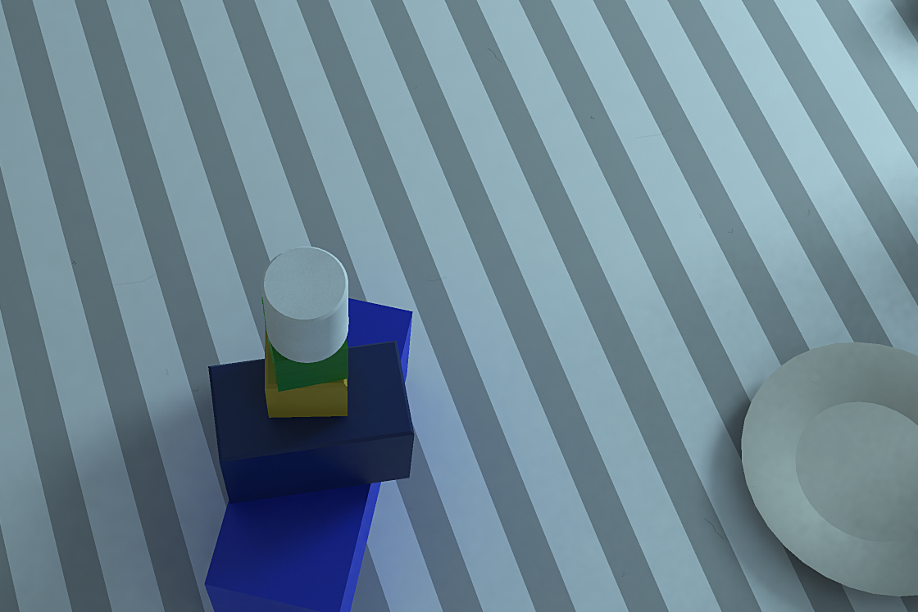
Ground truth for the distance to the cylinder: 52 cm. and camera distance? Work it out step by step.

Depth = 52.0 cm (from the question)
So the depth is 52.0 cm.
